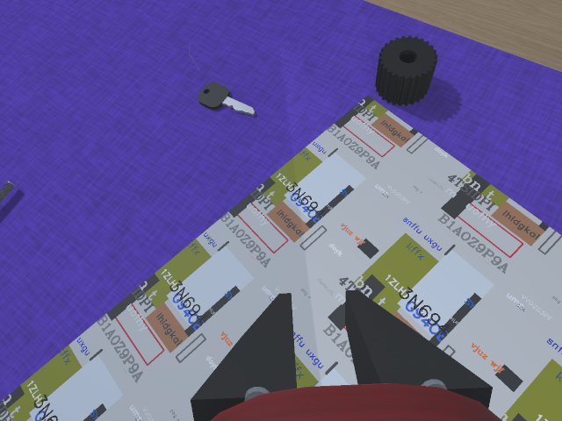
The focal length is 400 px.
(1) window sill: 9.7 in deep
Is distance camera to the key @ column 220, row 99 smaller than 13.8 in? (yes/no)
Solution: Yes
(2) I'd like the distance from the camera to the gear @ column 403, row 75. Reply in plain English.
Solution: 8.7 in.
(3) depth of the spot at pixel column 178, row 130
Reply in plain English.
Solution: 10 in from the camera.
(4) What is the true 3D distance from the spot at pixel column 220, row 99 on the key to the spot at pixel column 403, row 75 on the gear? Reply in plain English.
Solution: Estimated: 4.4 in.
